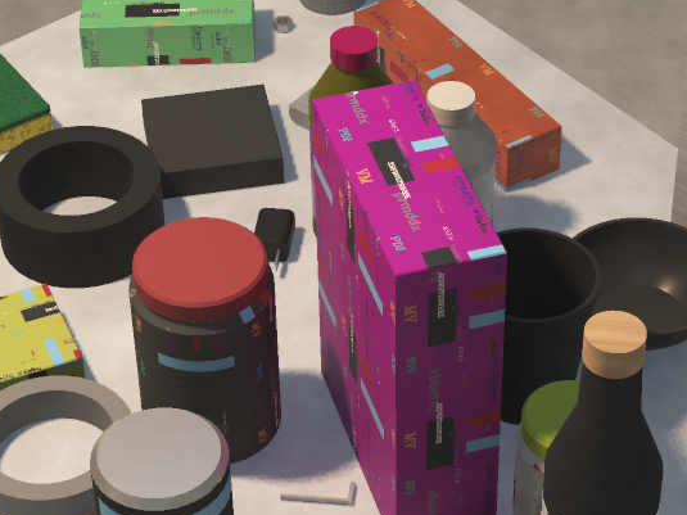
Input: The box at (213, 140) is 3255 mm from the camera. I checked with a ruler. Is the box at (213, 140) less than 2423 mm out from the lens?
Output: no
